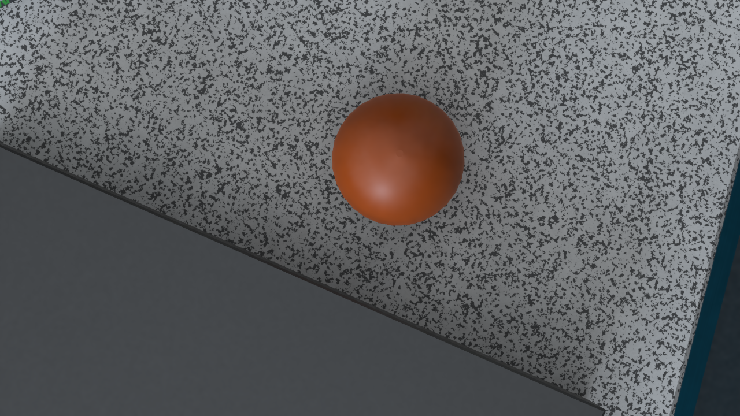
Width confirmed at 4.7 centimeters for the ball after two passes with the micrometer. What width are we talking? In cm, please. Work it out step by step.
Actual span: about 4.7 cm (as stated)
Answer: 4.7 cm
